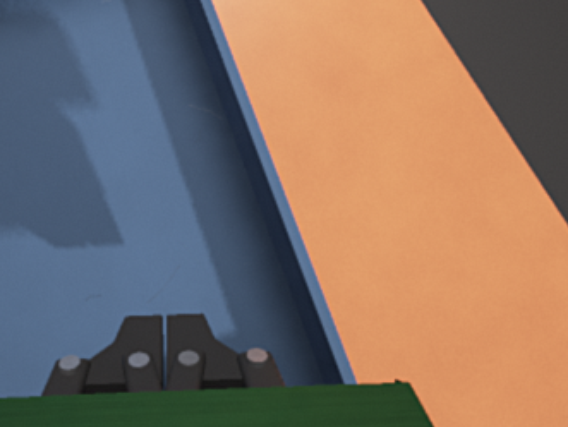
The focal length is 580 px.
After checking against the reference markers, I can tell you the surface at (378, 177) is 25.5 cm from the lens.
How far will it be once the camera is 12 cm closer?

13.5 cm

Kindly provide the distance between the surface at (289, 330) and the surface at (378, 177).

Approximately 7.4 cm

